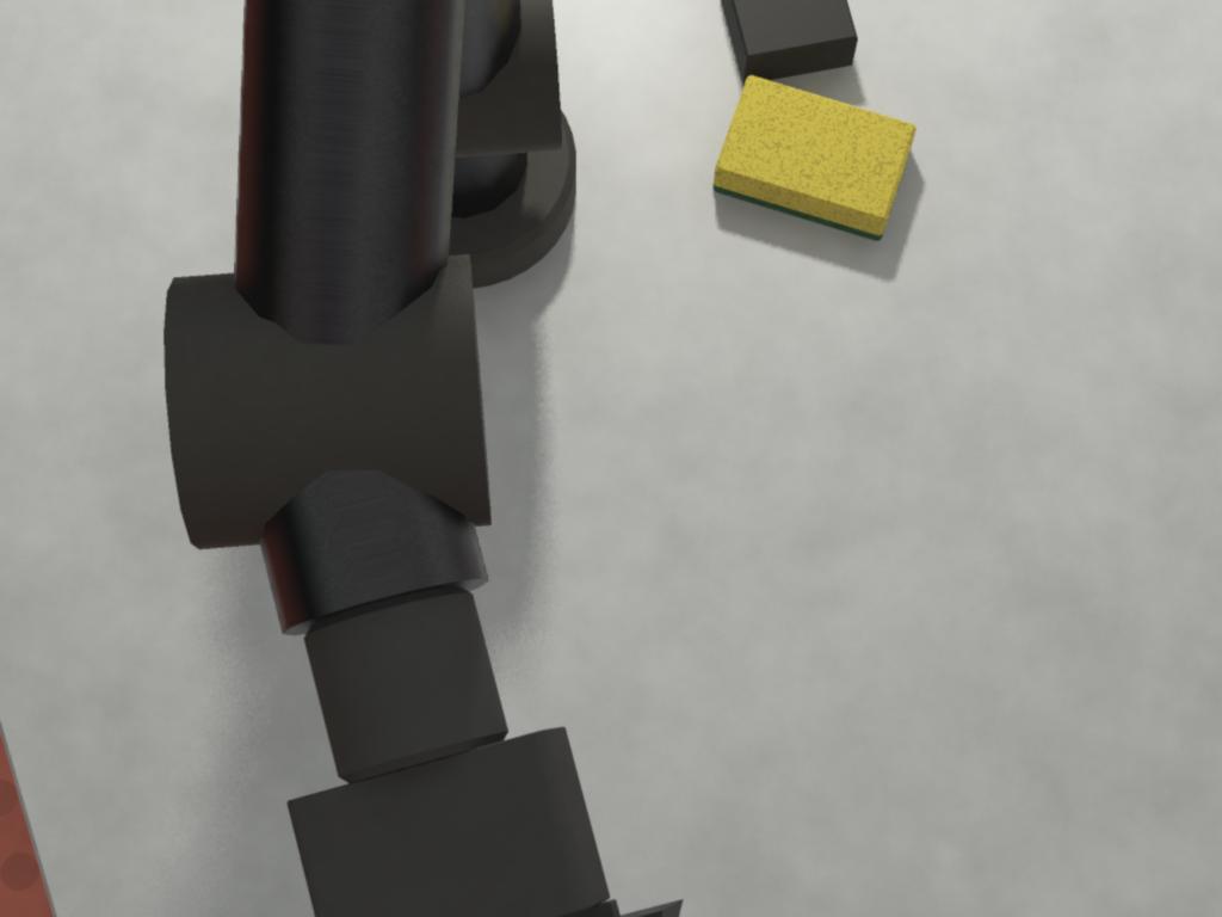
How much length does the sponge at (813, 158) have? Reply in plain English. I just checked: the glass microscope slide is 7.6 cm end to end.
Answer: That's around 9.1 cm.
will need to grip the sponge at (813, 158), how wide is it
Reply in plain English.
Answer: Maybe 6.2 cm.
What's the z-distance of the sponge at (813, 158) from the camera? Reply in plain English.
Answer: Approximately 118.2 cm.
